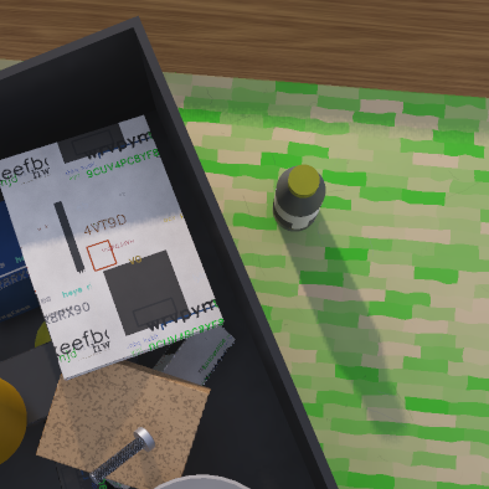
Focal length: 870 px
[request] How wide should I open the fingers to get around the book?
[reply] About 0.151 meters.
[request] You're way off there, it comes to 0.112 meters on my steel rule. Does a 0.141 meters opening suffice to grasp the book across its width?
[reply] Yes.
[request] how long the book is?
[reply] About 0.164 meters.
